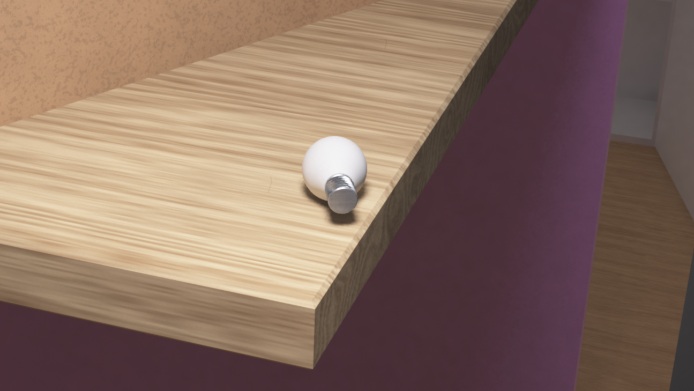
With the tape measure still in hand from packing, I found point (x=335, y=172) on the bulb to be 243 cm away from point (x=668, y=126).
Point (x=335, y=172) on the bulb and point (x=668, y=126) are 243 cm apart.
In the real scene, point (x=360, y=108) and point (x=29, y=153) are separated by 16.4 cm, point to point.
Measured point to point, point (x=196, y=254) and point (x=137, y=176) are 7.4 cm apart.
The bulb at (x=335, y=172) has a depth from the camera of 61.1 cm.
